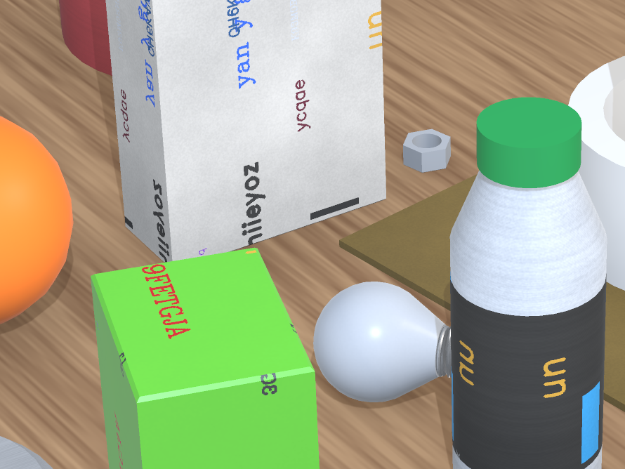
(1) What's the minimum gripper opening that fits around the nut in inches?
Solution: About 0.7in.
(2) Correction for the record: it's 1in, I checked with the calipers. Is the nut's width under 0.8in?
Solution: Nope.
